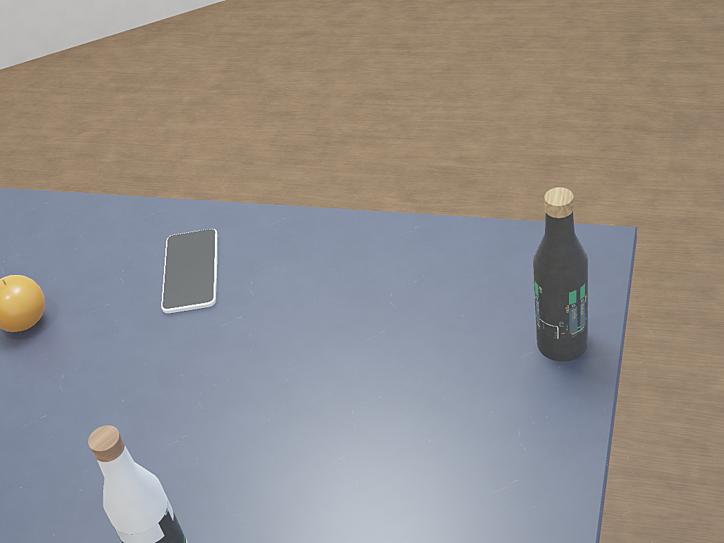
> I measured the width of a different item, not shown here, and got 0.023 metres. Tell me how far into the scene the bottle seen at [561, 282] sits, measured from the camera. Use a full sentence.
The depth of the bottle seen at [561, 282] is 1.208 metres.
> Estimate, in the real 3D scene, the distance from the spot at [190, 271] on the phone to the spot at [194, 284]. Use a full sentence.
The vector from the spot at [190, 271] on the phone to the spot at [194, 284] has a length of 0.029 metres.
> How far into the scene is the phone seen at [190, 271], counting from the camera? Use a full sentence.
The z-distance from the camera to the phone seen at [190, 271] is 1.496 metres.
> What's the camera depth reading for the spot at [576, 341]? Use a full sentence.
The depth at the spot at [576, 341] is 1.278 metres.
